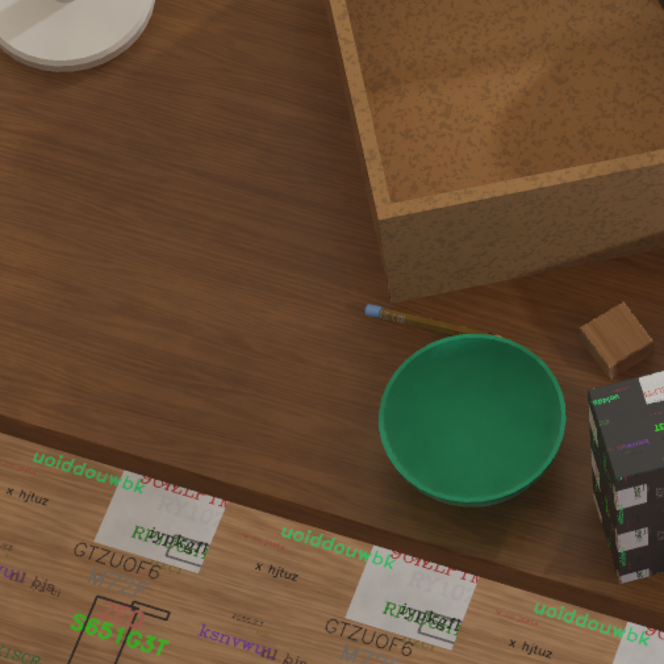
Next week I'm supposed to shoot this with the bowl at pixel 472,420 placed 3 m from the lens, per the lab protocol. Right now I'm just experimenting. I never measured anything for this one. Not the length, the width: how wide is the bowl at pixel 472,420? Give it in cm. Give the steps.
Distance ≈ 263.6 cm
Endpoints: (379, 420), (564, 420)
Size in pixels = 564 − 379 = 185 px
Focal length ≈ 3890 px
True size = distance × size in pixels / focal length = 263.6 × 185 / 3890 = 12.5 cm
